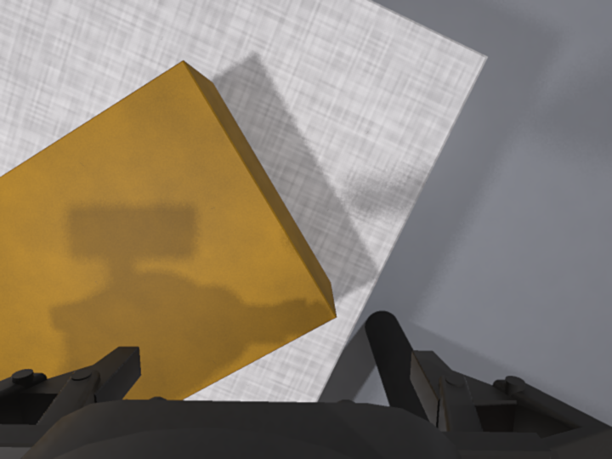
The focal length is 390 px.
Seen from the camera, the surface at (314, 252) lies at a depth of 29 cm.
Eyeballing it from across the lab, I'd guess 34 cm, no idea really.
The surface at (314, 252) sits 29 cm from the camera.
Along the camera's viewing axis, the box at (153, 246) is 22 cm out.
